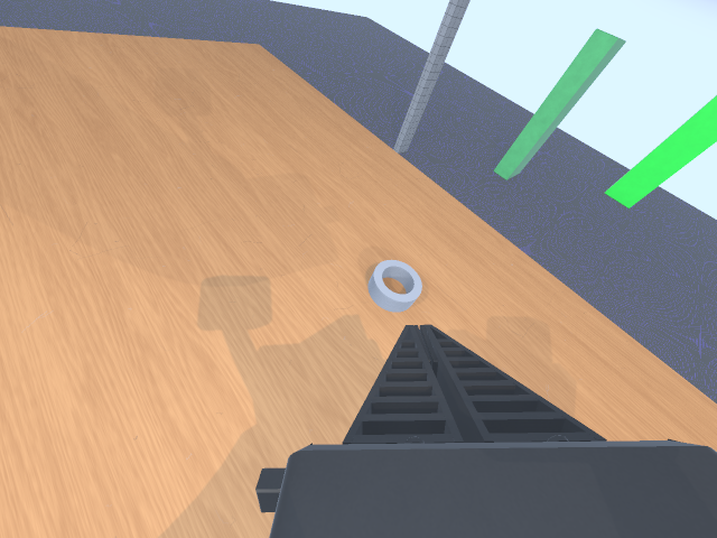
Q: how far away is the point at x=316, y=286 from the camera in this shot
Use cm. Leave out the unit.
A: 24.8
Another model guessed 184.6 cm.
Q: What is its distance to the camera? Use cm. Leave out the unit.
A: 24.8
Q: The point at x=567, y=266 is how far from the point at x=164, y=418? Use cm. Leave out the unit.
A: 202
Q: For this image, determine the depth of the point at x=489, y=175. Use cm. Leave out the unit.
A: 212.6
